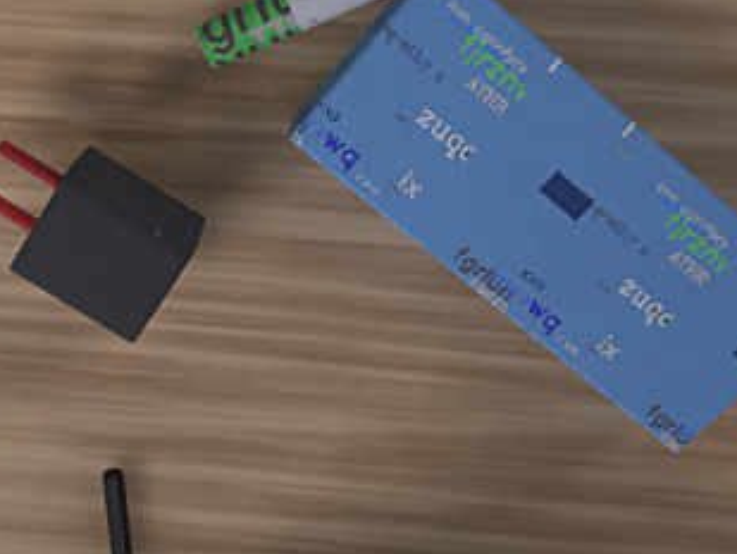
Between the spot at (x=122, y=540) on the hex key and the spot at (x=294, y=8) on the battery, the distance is 0.15 m.
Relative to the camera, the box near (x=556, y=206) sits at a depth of 0.232 m.
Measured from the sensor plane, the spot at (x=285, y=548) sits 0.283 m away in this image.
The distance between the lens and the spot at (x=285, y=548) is 0.283 m.
